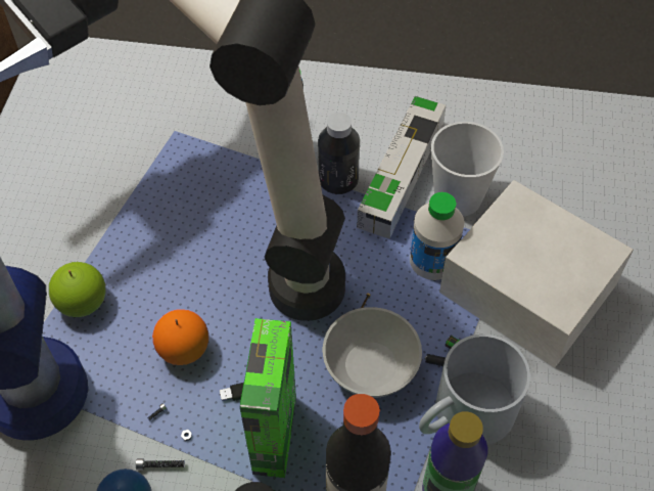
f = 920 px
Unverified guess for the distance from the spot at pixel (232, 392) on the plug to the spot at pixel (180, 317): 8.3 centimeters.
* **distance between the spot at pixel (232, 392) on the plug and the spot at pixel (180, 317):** 10.1 centimeters
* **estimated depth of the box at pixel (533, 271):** 102.8 centimeters
